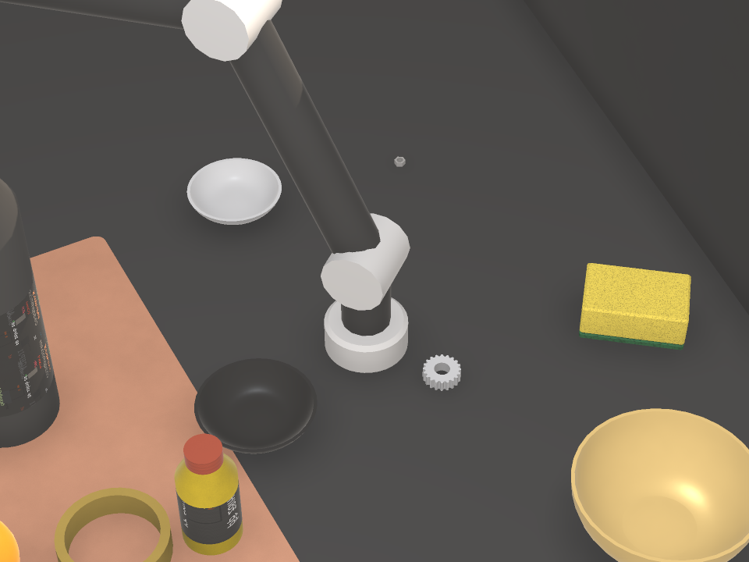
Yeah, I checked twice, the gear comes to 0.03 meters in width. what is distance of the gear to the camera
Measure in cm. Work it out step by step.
True span ≈ 3.0 cm (your figure)
Opposite edges: (423, 372), (460, 372)
Apparent span = 460 - 423 = 37 px
Focal length ≈ 1620 px
Depth = focal length · true span / apparent span = 1620 · 3.0 / 37 = 131.4 cm
